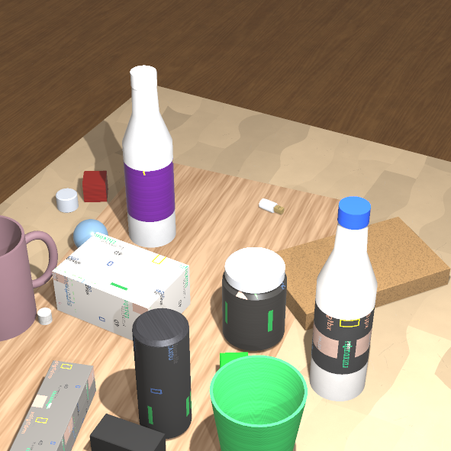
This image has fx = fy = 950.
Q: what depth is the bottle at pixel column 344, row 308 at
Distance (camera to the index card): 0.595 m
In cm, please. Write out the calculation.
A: Physical size ~ 5.8 cm
Opposite edges: (315, 296), (374, 301)
Size in pixels = sqrt((374 - 315)**2 + (301 - 296)**2) = 59 px
Distance = focal length * physical size / size in pixels = 950 * 5.8 / 59 = 93.4 cm
